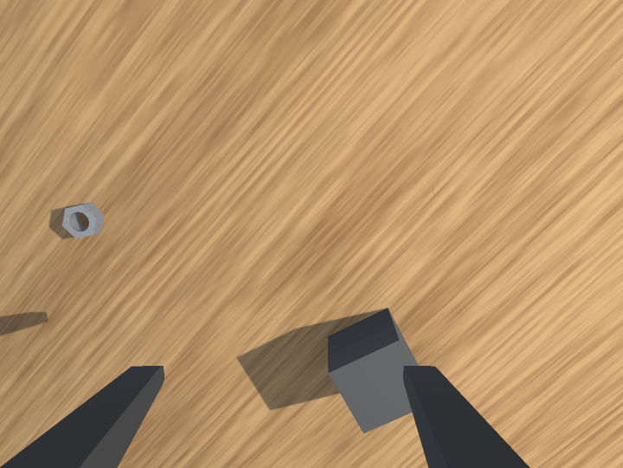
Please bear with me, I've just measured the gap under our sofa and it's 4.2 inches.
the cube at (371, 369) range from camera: 7.8 inches
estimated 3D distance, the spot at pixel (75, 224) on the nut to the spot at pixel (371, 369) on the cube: 6.5 inches
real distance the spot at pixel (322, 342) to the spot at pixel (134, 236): 4.6 inches
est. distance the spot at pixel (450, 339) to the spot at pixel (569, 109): 5.1 inches
